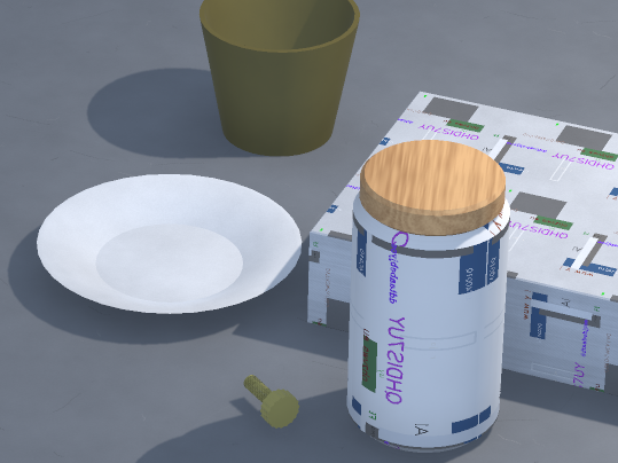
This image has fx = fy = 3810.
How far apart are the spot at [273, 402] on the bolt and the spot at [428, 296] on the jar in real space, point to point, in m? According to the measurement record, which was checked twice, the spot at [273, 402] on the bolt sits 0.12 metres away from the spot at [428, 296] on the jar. 0.12
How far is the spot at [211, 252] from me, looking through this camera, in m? 2.21
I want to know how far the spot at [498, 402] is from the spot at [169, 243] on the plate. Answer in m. 0.26
